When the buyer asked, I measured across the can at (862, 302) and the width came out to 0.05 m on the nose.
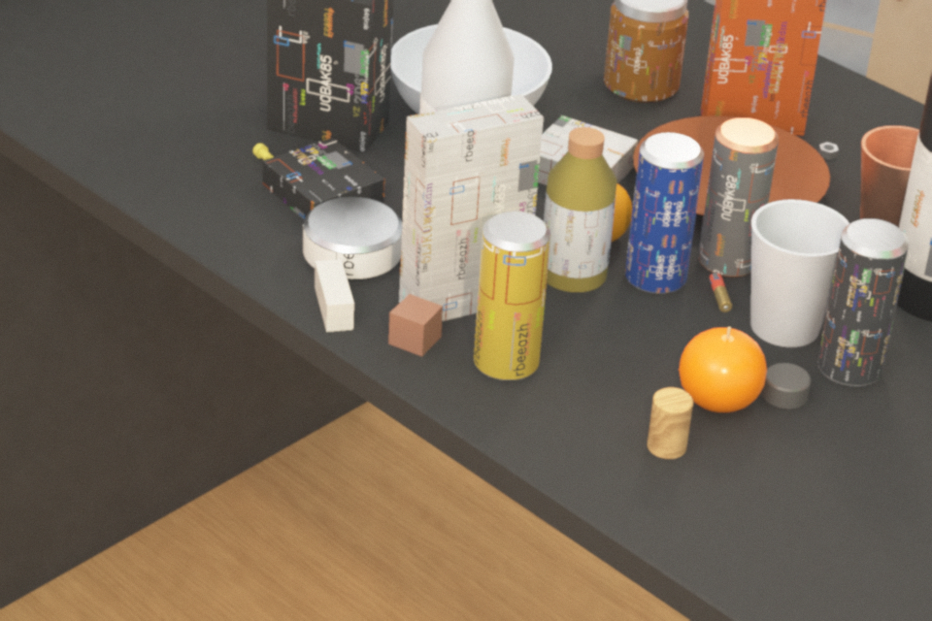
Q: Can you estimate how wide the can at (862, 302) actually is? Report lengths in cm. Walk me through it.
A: Actual span ≈ 5.0 cm, as given
Answer: 5.0 cm
